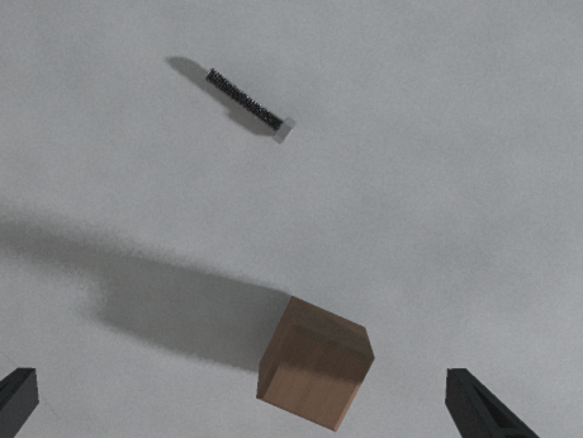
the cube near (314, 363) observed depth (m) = 0.15
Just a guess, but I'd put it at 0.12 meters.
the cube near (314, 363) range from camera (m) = 0.15
